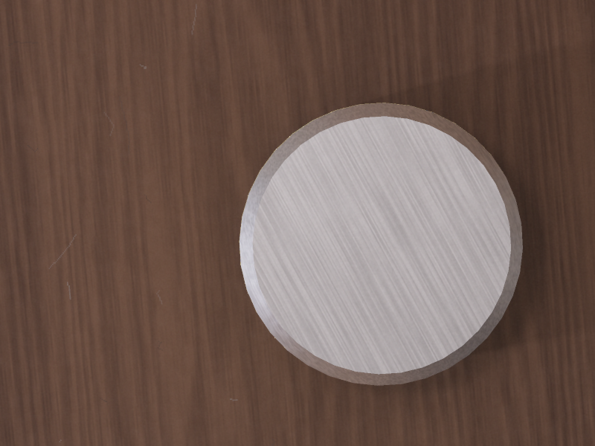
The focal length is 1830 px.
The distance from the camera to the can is 54 centimeters.
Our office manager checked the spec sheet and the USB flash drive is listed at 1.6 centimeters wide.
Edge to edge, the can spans 8 centimeters.
